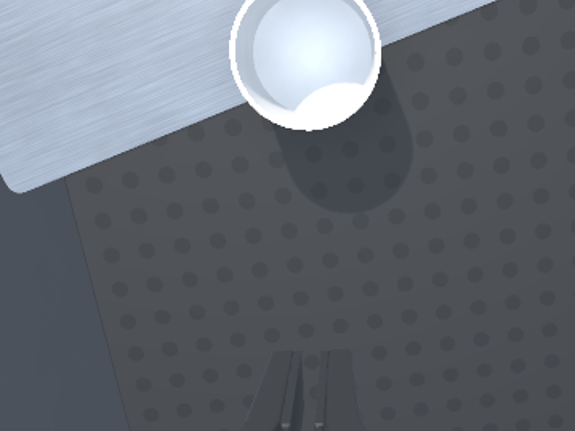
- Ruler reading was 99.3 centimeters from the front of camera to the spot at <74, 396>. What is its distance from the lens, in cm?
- 99.3 centimeters.
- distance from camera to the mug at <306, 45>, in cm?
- 50.6 centimeters.
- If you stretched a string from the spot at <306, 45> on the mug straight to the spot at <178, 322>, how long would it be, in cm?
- 24.6 centimeters.
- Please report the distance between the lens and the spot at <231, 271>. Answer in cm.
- 55.7 centimeters.
